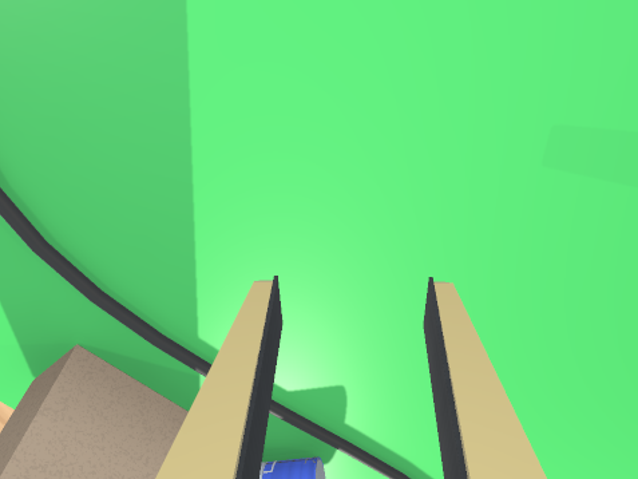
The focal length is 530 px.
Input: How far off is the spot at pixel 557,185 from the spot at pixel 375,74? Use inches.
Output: 2.7 inches
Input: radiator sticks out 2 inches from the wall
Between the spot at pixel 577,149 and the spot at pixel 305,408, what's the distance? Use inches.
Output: 6.1 inches
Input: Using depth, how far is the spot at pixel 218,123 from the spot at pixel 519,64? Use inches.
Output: 3.5 inches
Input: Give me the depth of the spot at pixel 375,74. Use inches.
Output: 5.8 inches
